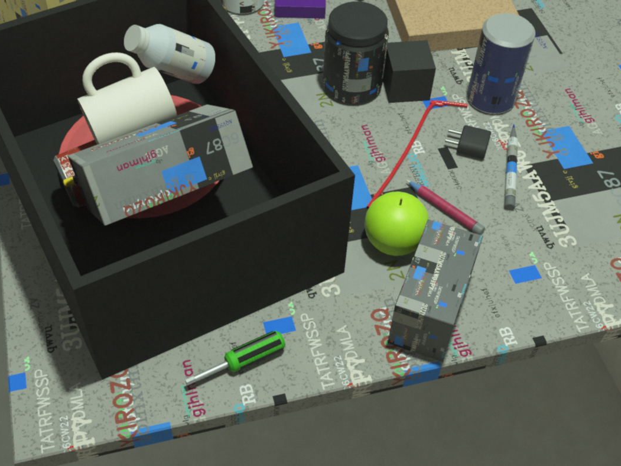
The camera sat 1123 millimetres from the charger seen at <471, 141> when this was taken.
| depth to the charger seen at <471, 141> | 1123 millimetres |
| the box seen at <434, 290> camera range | 913 millimetres |
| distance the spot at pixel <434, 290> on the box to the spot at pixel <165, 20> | 504 millimetres |
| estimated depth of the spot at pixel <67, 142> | 1102 millimetres |
